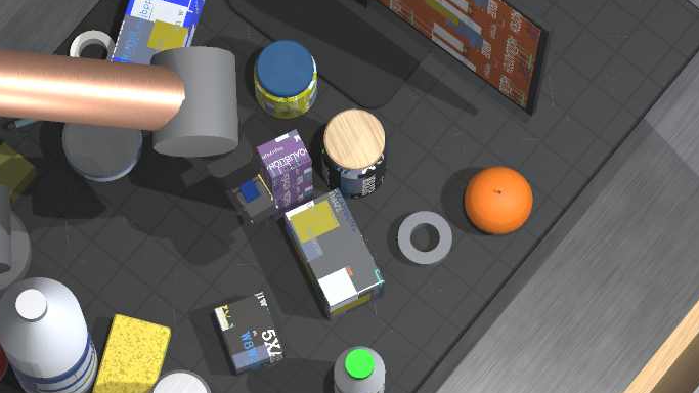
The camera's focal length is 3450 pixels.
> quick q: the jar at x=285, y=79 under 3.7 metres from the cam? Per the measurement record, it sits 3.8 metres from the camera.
No
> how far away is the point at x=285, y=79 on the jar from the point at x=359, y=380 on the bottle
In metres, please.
0.4 metres
